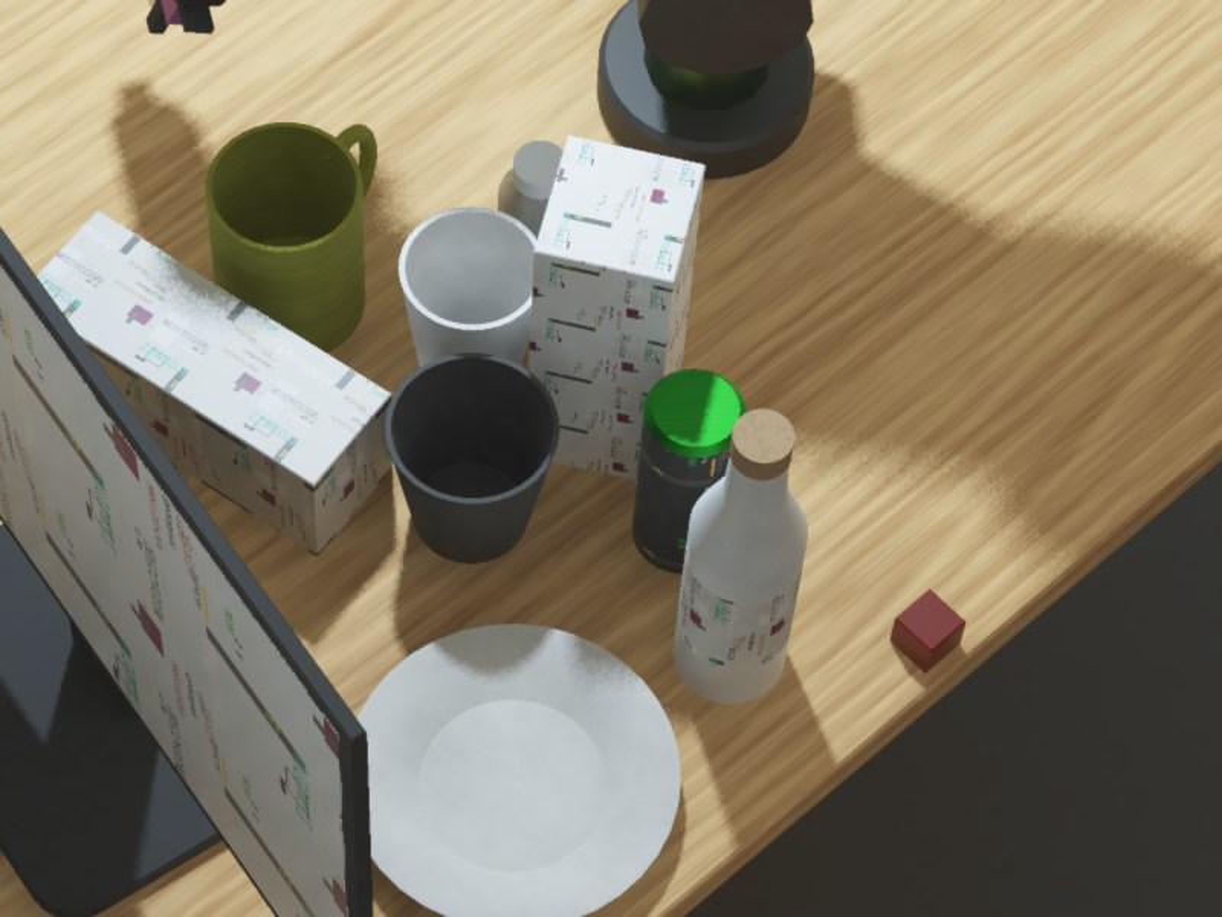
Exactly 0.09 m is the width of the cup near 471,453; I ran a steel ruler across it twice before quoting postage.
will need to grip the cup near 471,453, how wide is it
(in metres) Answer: No need to estimate: it's 0.09 m.
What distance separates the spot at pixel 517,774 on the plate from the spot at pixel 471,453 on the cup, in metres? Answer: I get 0.19 m.
